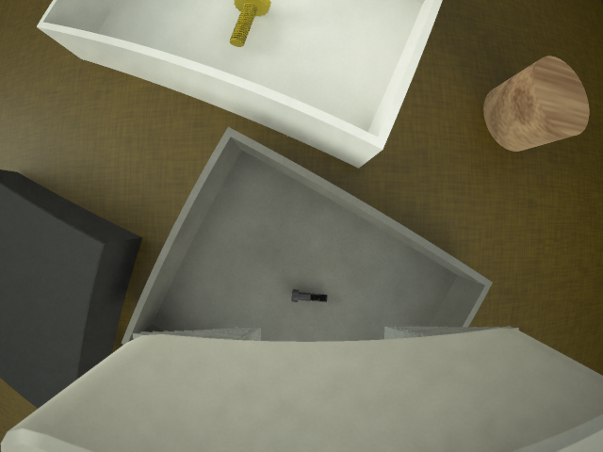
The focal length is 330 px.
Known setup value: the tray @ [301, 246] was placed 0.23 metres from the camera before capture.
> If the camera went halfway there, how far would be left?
Going by the figure you gave, it's 0.115 metres.
